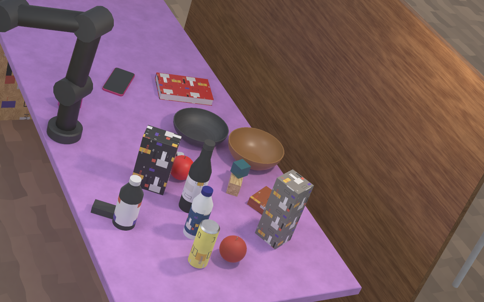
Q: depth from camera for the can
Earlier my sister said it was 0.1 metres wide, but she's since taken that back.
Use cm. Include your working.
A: Actual span ≈ 5.2 cm
Endpoints: (194, 240), (213, 247)
Span in the image = √((213 − 194)² + (247 − 240)²) = 20 px
Focal length ≈ 860 px
Distance = focal length × actual span / span in the image = 860 × 5.2 / 20 = 223.6 cm
